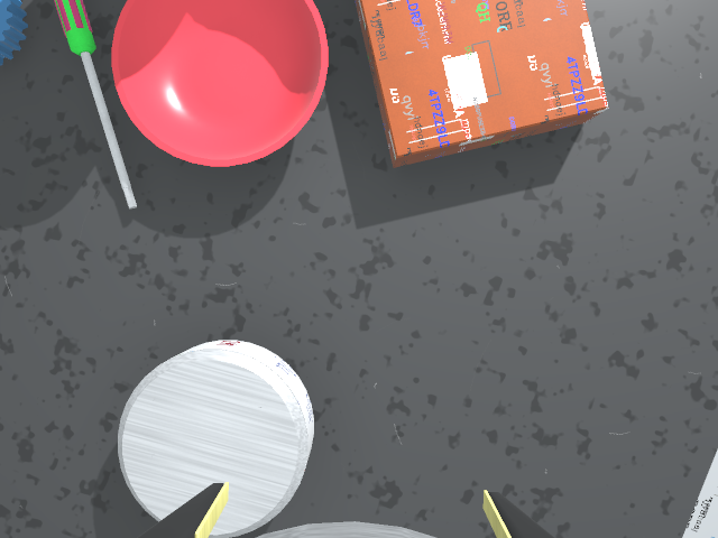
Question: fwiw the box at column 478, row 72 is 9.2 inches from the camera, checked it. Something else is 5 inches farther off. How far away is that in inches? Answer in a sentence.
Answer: That comes to 14.2 inches.

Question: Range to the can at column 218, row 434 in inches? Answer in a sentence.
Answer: It's 9 inches away.

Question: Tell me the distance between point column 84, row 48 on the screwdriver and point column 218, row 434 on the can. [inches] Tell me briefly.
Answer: 7.8 inches

